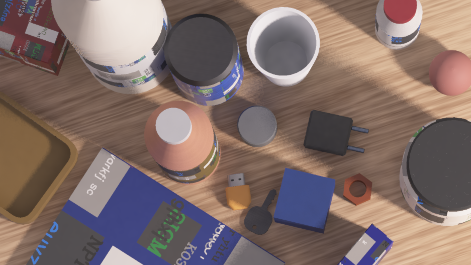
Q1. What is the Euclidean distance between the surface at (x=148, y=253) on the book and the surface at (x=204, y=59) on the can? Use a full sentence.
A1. The surface at (x=148, y=253) on the book and the surface at (x=204, y=59) on the can are 0.21 m apart.

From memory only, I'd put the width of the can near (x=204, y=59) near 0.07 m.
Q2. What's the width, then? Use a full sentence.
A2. Edge to edge, the can near (x=204, y=59) spans 0.06 m.

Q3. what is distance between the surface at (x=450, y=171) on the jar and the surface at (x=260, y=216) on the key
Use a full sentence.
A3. Measured point to point, the surface at (x=450, y=171) on the jar and the surface at (x=260, y=216) on the key are 0.21 m apart.

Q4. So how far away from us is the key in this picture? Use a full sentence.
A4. The depth of the key is 1.96 m.

